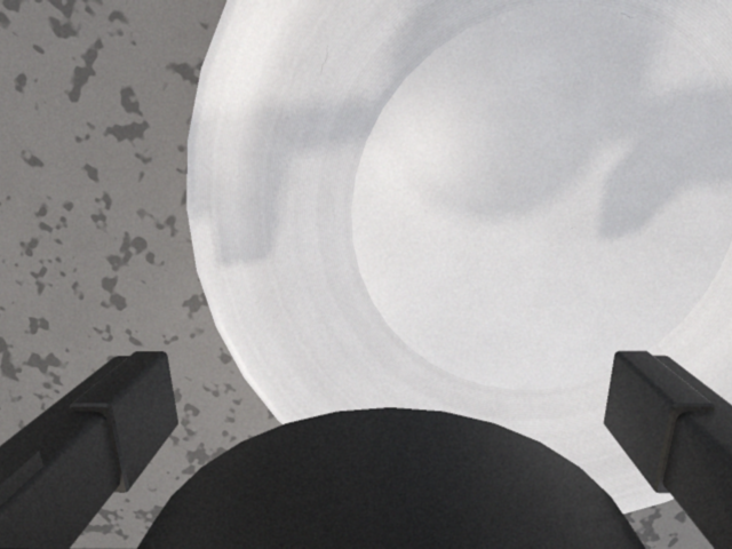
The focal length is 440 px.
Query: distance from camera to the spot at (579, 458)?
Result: 18.2 cm
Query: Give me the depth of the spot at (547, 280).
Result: 17.1 cm
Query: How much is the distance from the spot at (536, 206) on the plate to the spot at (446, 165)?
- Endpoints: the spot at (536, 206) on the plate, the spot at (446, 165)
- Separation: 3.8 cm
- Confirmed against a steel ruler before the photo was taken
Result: 3.8 cm
